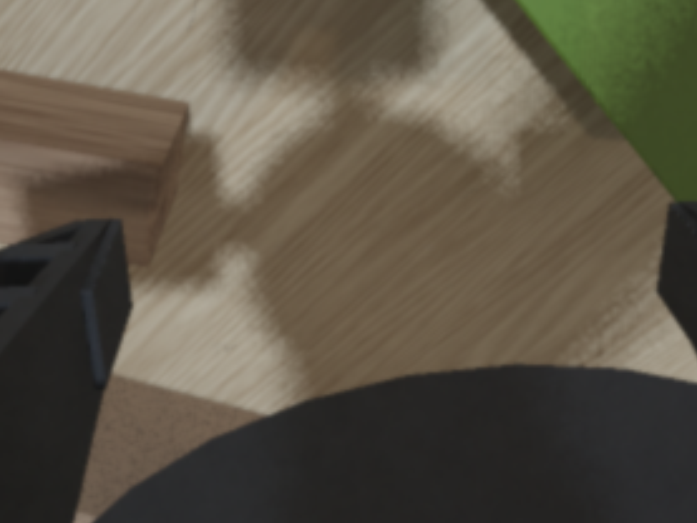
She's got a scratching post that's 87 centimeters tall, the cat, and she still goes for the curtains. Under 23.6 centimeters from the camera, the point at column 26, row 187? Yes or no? Yes.
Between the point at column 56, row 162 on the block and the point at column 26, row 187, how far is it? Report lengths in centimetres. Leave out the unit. 1
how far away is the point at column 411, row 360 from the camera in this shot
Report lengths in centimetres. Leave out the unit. 26.1
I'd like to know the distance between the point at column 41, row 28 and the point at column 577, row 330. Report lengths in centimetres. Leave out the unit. 17
